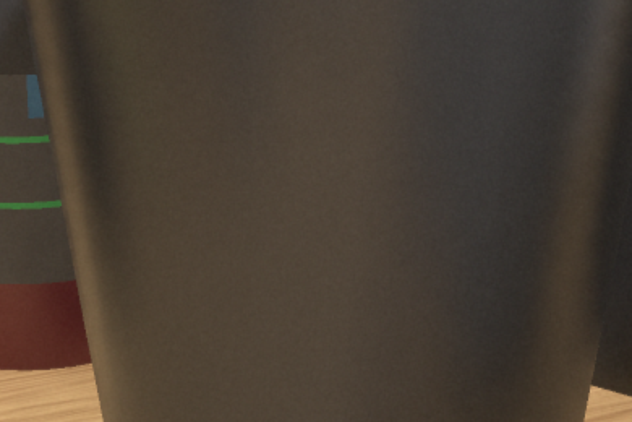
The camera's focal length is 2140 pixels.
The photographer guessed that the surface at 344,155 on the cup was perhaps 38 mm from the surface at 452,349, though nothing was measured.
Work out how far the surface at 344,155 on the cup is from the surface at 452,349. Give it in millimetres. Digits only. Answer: 30
